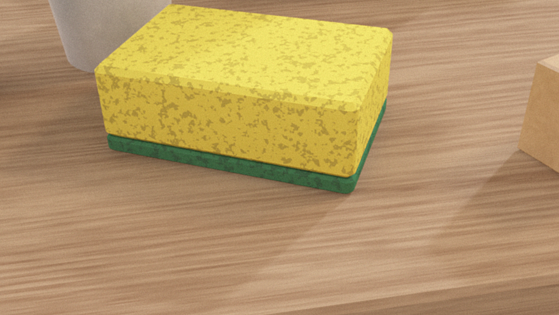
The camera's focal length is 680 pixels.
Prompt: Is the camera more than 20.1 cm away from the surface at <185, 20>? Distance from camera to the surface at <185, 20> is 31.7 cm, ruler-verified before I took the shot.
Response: Yes

